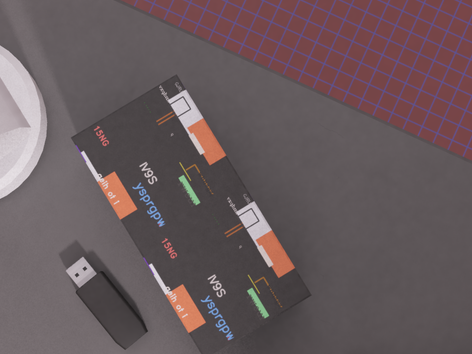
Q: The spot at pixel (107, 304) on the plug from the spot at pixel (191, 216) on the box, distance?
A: ~93 mm.
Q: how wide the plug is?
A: ~18 mm.
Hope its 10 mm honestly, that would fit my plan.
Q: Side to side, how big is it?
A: ~18 mm.
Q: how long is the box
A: ~124 mm.
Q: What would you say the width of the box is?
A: ~59 mm.
